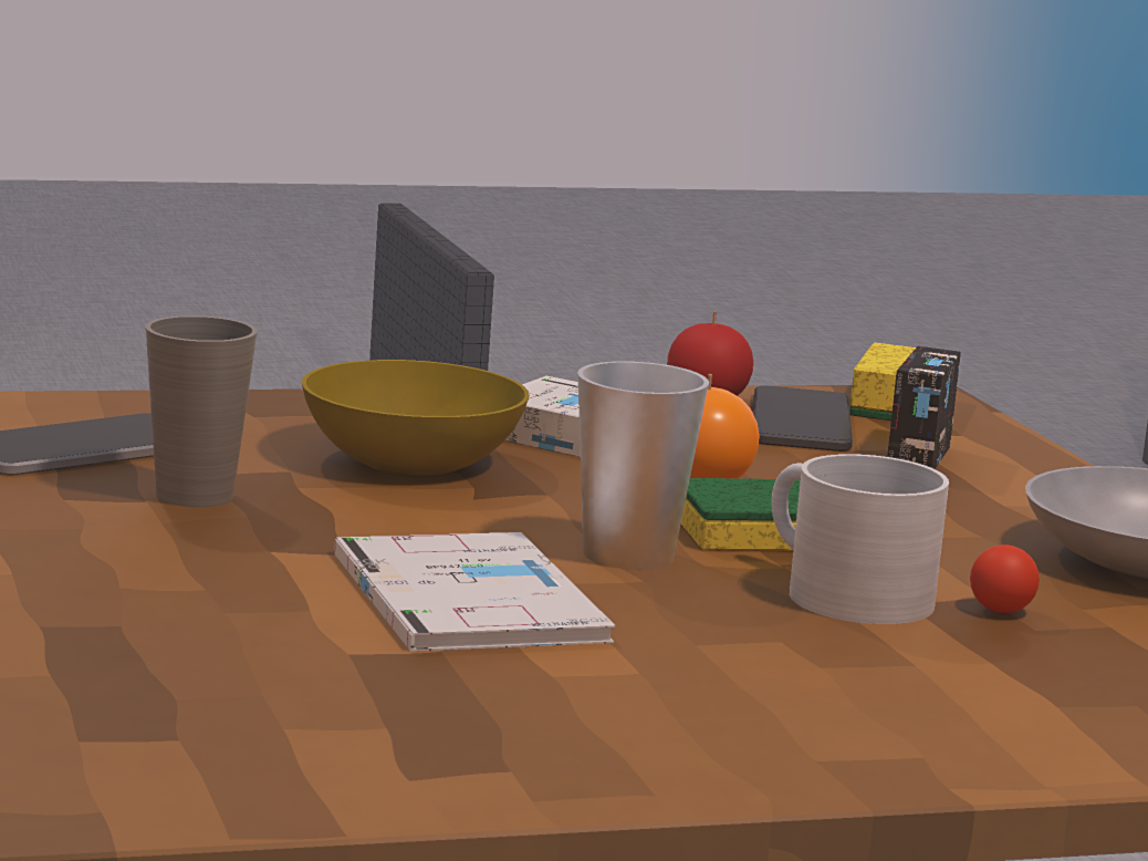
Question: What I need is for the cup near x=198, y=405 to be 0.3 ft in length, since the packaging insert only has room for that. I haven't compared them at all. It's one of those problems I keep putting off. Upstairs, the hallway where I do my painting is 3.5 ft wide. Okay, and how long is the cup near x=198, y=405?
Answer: 0.4 ft

